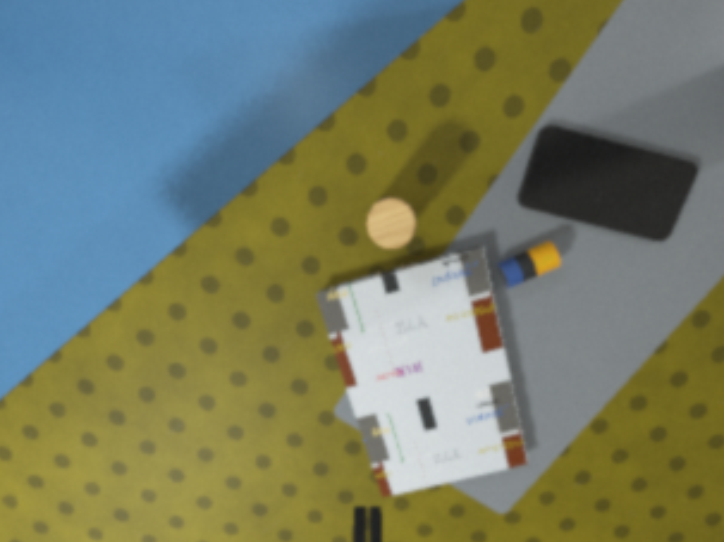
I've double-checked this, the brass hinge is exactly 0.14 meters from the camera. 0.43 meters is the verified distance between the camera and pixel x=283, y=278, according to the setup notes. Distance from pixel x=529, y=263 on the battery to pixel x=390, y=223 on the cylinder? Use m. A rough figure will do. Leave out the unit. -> 0.14
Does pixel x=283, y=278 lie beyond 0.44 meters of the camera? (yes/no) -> No.
